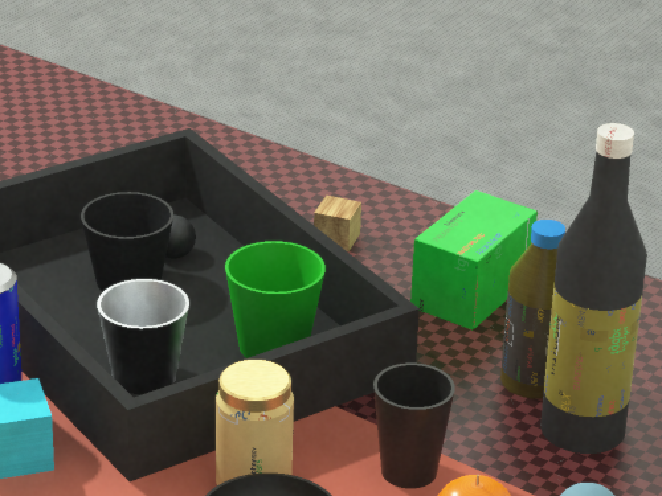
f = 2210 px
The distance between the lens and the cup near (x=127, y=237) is 2.07 meters.
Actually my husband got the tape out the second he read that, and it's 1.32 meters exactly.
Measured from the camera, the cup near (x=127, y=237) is 1.32 meters away.
